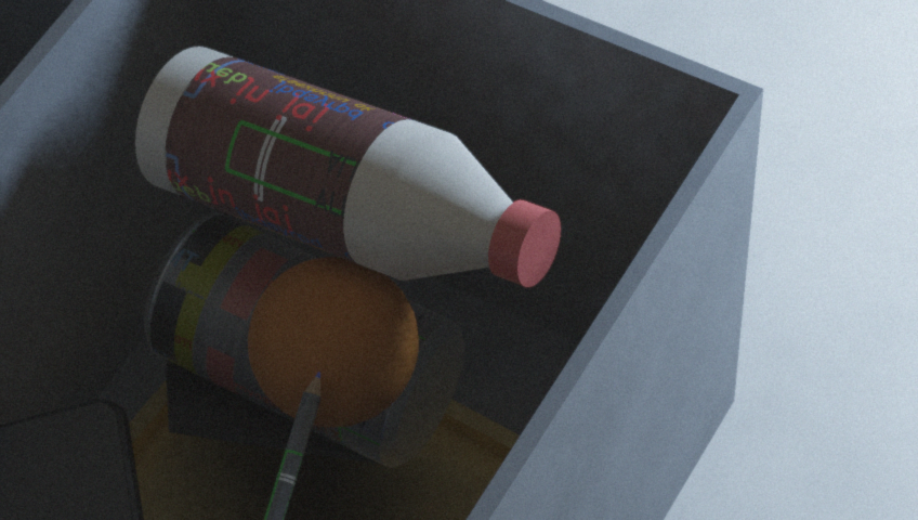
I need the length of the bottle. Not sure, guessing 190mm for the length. Estimated 176mm.
